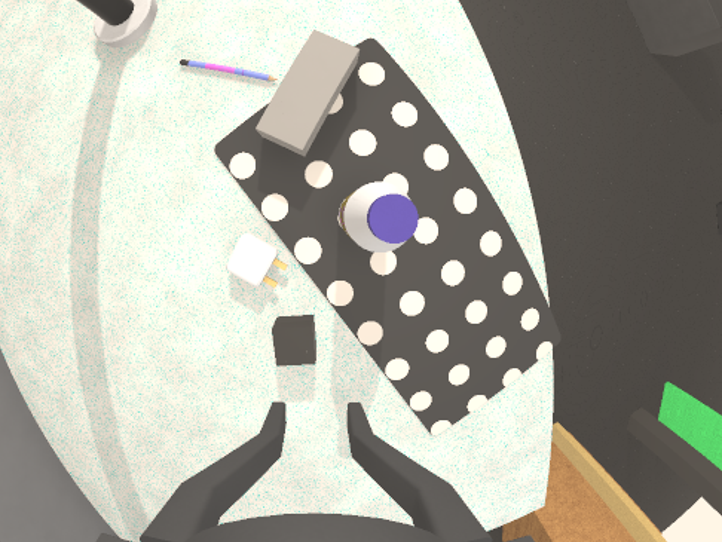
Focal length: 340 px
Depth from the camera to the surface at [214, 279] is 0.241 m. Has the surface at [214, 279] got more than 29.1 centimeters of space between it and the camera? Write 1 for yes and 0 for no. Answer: 0
